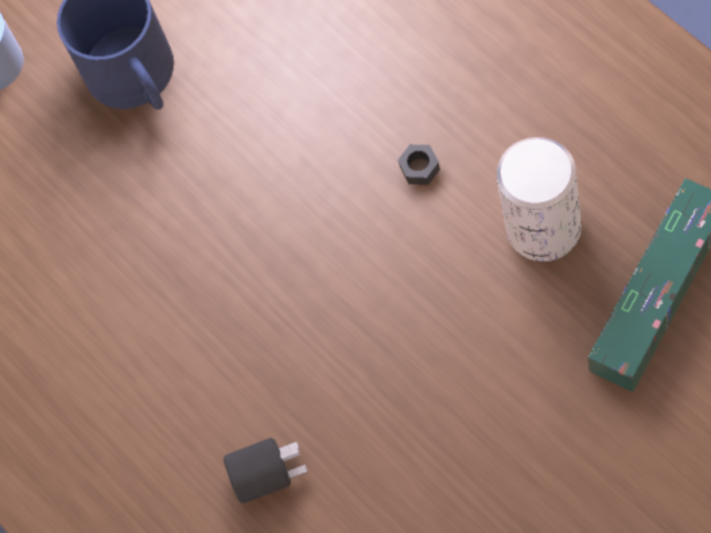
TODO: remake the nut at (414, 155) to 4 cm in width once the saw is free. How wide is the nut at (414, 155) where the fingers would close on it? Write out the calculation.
Depth ≈ 191.7 cm
Edge pixels: (402, 172), (435, 156)
Apparent size = √((435 − 402)² + (172 − 156)²) = 37 px
Focal length ≈ 2140 px
Physical size = depth × apparent size ÷ focal length = 191.7 × 37 ÷ 2140 = 3.3 cm
